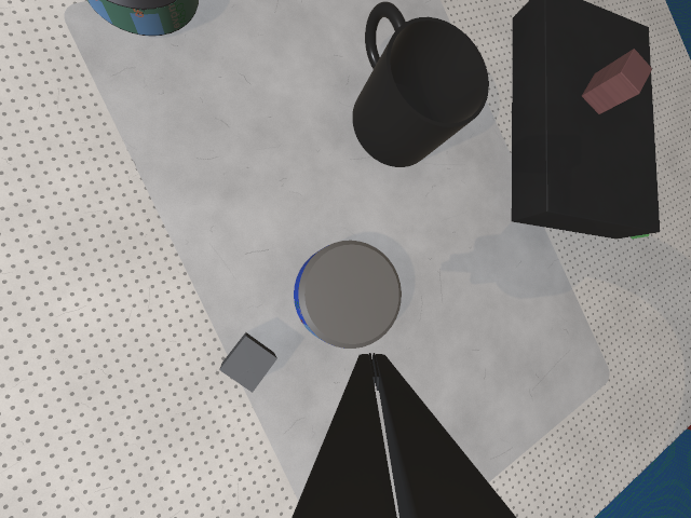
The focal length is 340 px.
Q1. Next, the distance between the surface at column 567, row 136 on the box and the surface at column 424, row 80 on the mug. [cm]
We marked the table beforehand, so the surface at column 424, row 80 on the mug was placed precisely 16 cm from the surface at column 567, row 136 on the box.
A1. 16 cm.

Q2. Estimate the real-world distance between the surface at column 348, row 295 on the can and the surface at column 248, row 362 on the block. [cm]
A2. 9.1 cm.

